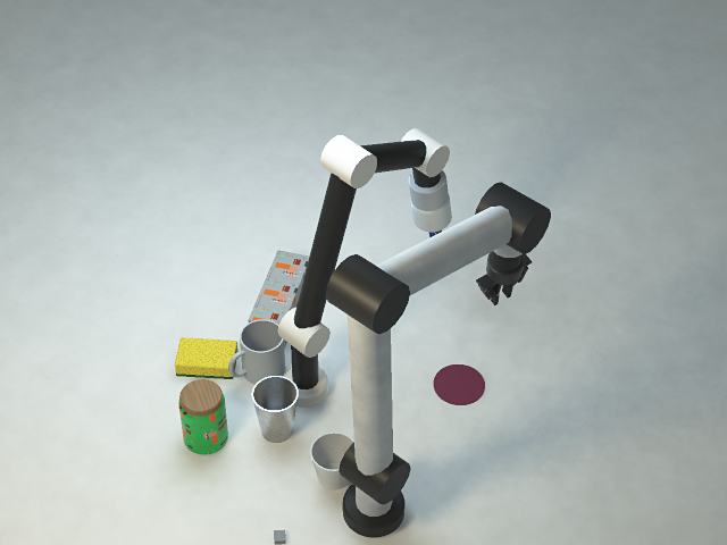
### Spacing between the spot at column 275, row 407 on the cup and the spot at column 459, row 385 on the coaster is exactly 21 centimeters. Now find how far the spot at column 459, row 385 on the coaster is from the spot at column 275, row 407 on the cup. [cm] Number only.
21

